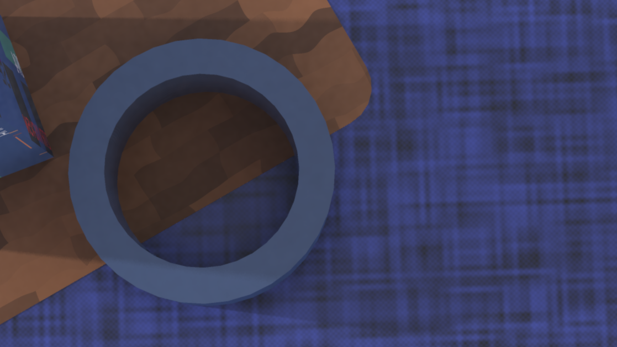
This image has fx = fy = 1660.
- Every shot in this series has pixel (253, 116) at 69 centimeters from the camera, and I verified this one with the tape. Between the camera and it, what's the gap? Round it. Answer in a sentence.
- You said it's 69 centimeters.
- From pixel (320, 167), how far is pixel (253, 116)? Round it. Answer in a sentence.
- It comes to 6 centimeters.
